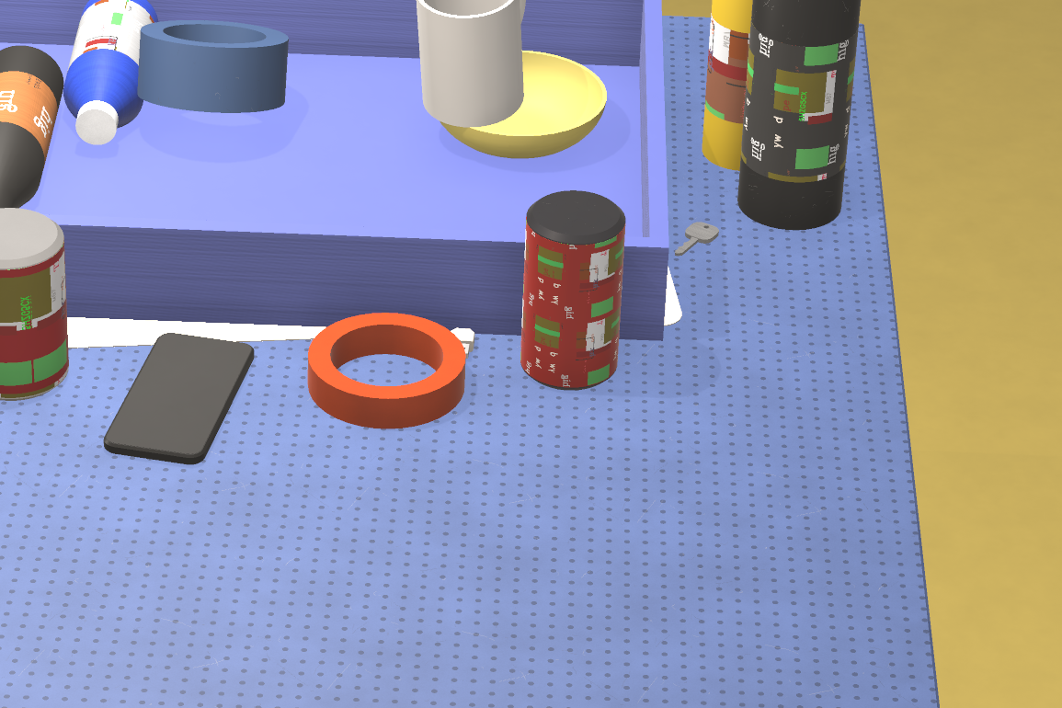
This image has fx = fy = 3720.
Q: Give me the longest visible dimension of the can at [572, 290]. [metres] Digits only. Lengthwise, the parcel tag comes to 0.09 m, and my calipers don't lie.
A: 0.13
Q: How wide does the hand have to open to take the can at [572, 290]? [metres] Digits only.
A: 0.07
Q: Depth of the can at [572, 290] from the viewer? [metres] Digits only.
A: 2.46
